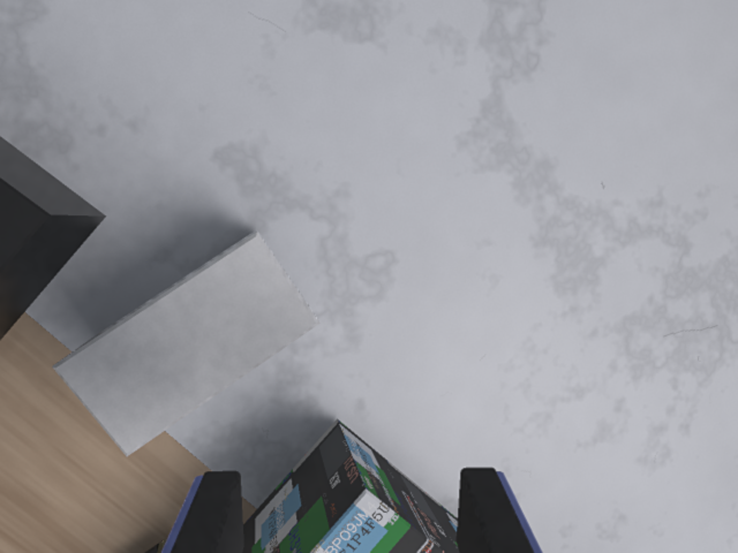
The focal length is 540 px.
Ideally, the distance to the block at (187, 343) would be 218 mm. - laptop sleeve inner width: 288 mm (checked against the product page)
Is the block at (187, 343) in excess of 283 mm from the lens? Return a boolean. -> False
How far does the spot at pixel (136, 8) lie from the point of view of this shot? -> 215 mm
